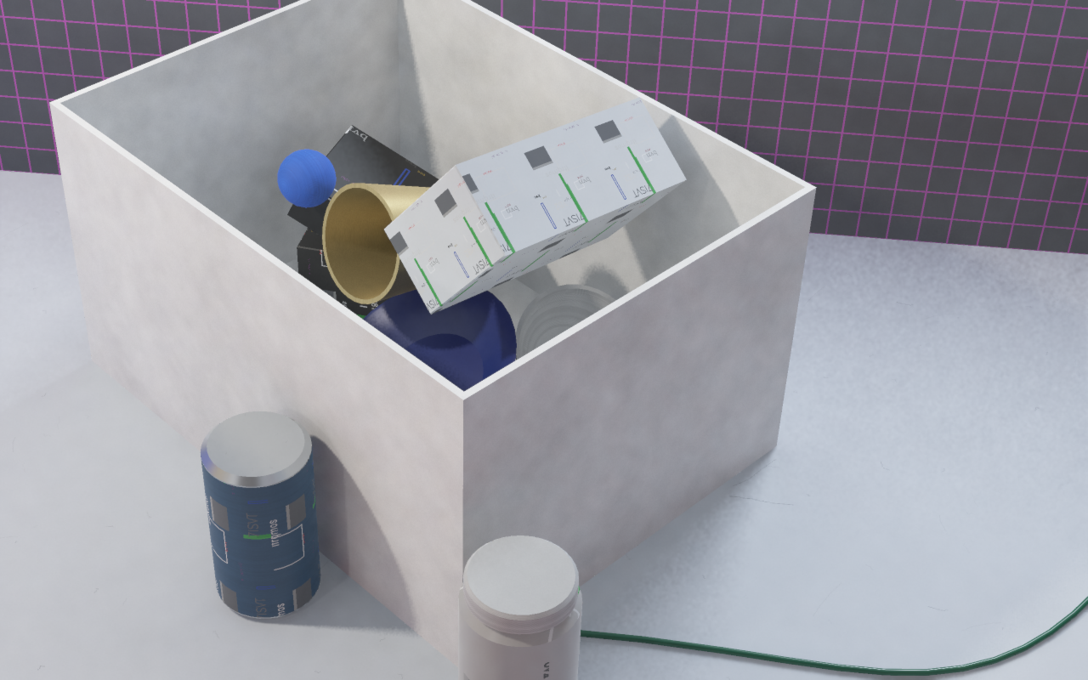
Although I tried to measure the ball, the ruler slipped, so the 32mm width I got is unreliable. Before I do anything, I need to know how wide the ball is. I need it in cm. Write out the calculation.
Depth ≈ 122.4 cm
Edge pixels: (277, 178), (335, 178)
Size in the image = 335 - 277 = 58 px
Focal length ≈ 1810 px
True size = depth * size in the image / focal length = 122.4 * 58 / 1810 = 3.9 cm
